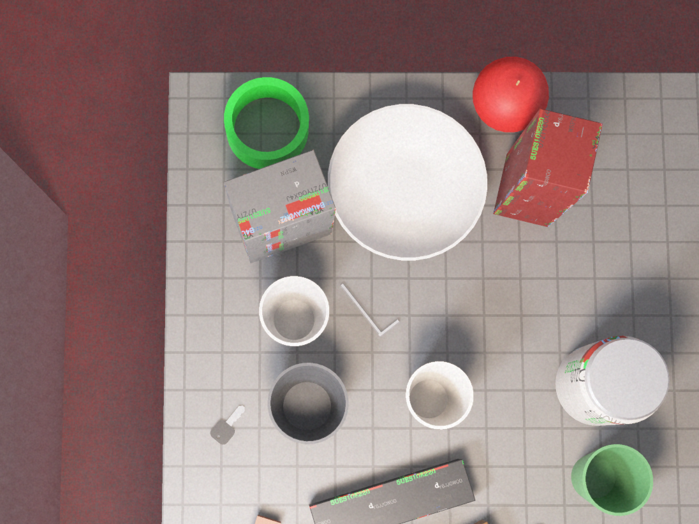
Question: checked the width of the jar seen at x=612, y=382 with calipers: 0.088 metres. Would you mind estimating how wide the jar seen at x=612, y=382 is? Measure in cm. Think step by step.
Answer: Real size ~ 8.8 cm (your figure)
So the width is 8.8 cm.
